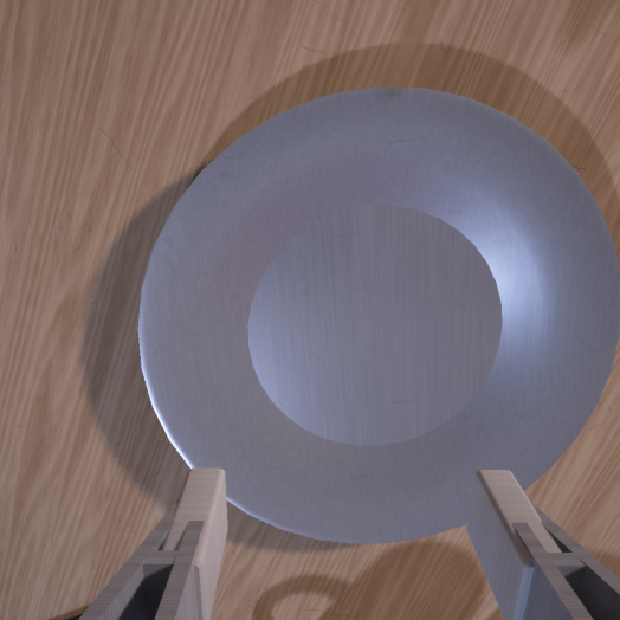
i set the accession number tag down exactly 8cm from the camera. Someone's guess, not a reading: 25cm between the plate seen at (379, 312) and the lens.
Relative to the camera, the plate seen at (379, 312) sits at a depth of 22cm.
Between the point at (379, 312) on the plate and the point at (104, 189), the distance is 13cm.
